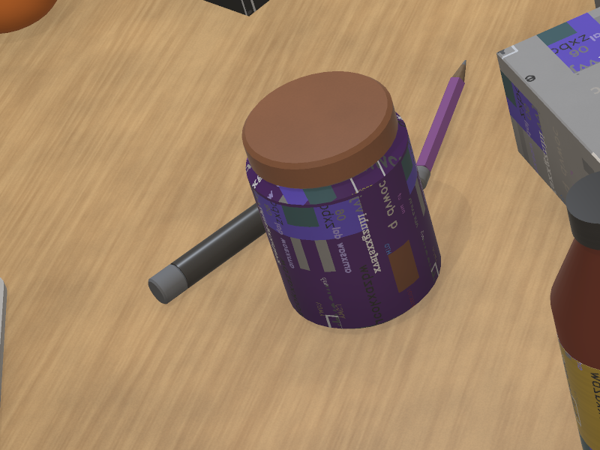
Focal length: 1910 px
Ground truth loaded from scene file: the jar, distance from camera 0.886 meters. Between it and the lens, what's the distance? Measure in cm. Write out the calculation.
Distance from the camera ≈ 88.6 cm (from the question)
No estimate is needed, so the answer is 88.6 cm.
